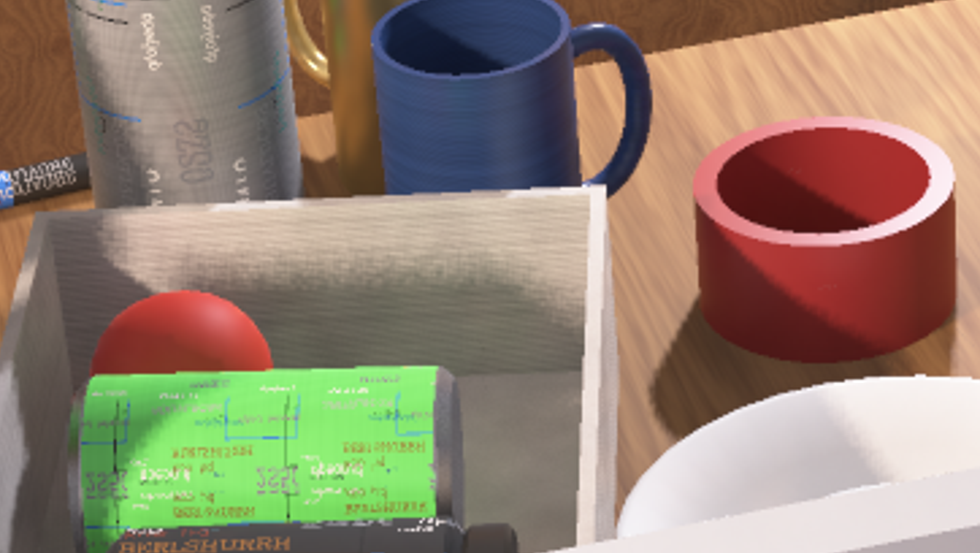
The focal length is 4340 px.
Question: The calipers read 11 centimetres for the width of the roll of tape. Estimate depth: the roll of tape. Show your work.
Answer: Real span = 11.0 cm (from the question)
Edge pixels: (697, 243), (955, 236)
Span in the image = √((955 − 697)² + (243 − 236)²) = 258 px
Depth = focal length × real span / span in the image = 4340 × 11.0 / 258 = 185.0 cm
